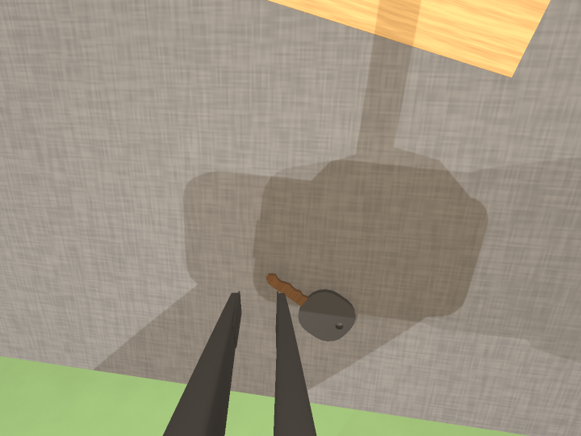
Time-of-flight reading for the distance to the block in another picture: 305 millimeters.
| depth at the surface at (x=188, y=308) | 177 millimeters. |
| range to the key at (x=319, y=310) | 163 millimeters. |
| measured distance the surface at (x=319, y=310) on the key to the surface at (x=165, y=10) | 149 millimeters. |
